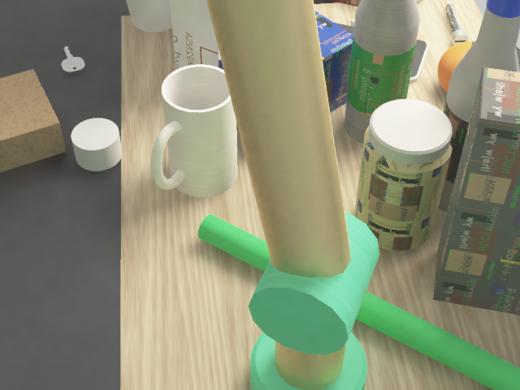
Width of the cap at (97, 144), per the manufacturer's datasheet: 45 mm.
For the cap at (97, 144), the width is 45 mm.
